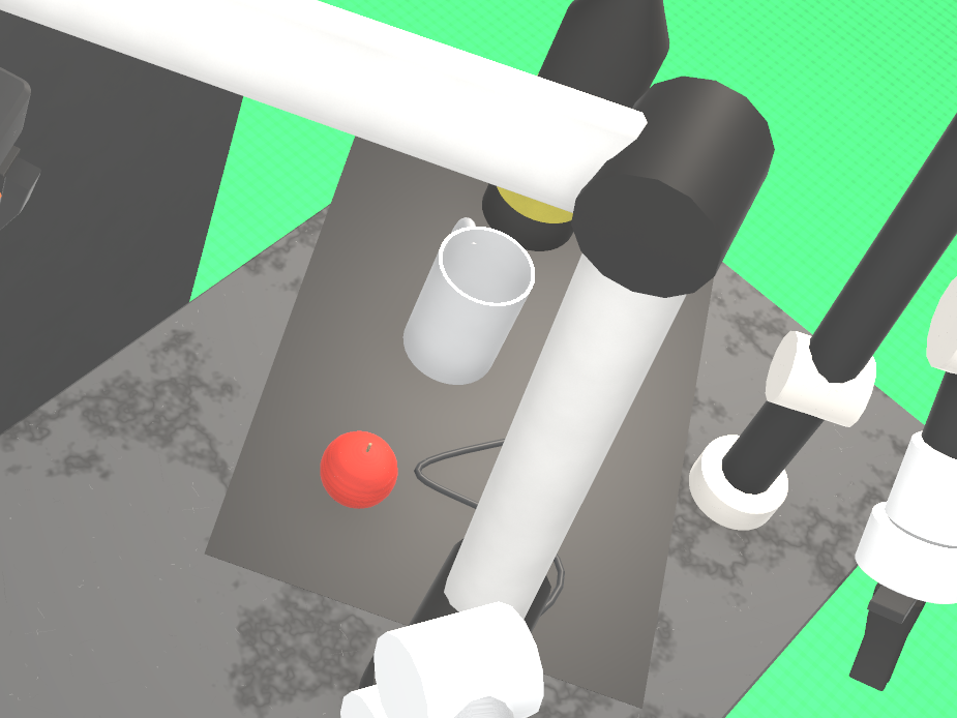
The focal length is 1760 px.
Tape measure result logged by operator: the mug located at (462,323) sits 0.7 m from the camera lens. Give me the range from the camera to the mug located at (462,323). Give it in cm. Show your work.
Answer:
Distance ≈ 70.0 cm (from the question)
So the depth is 70.0 cm.
